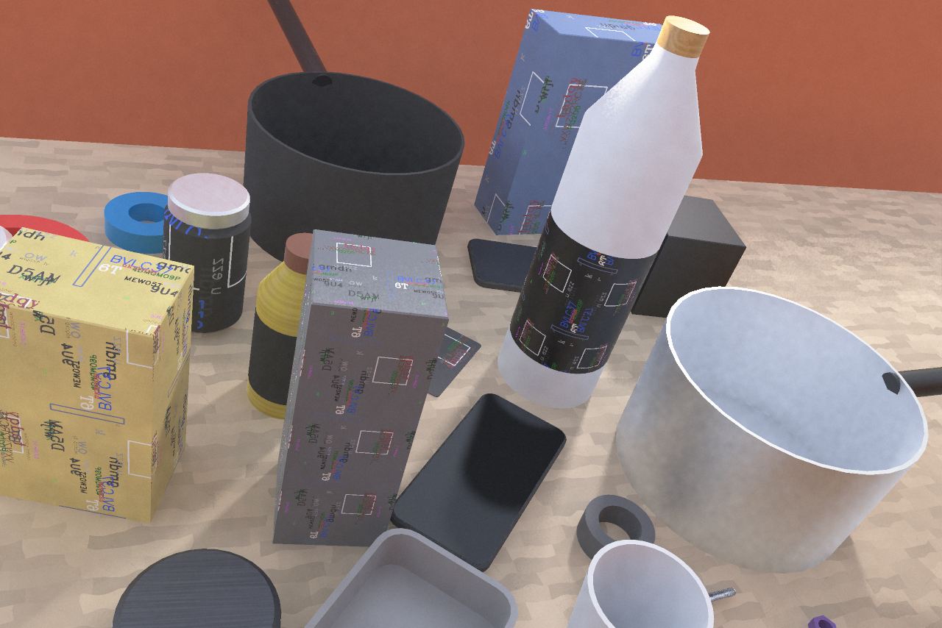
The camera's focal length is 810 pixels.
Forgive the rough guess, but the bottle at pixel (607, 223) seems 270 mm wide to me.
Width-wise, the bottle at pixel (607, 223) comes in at 84 mm.
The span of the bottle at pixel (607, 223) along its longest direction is 315 mm.
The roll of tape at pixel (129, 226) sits 697 mm from the camera.
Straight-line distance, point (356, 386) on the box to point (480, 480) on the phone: 183 mm.
